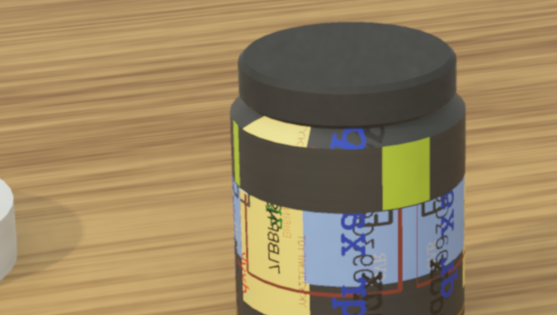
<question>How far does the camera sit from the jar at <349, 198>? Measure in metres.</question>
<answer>0.722</answer>
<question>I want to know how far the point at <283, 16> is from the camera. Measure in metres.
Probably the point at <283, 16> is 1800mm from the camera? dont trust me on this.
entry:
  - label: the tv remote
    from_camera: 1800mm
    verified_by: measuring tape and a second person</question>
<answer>1.174</answer>
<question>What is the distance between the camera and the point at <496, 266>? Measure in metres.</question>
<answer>0.856</answer>
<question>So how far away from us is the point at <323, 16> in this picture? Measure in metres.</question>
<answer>1.173</answer>
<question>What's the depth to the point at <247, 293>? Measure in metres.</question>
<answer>0.758</answer>
